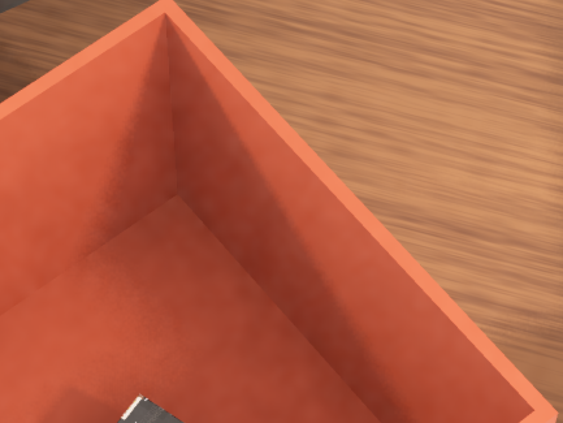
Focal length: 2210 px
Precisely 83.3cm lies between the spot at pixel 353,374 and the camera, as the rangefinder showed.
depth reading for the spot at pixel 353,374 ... 83.3cm
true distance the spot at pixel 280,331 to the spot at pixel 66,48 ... 15.8cm
